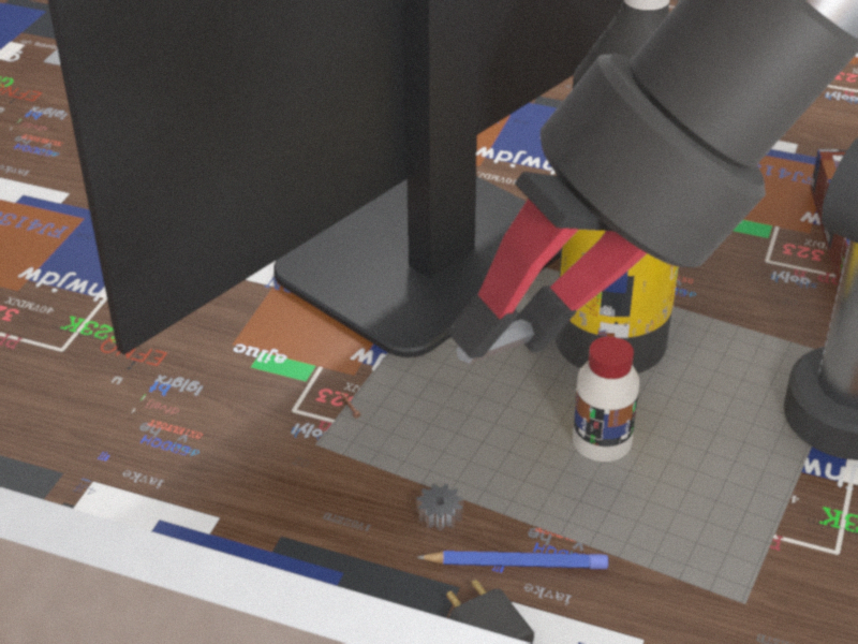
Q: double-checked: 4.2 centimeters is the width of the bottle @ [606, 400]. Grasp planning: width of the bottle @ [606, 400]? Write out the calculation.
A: Actual size ≈ 4.2 cm, as given
So the width is 4.2 cm.
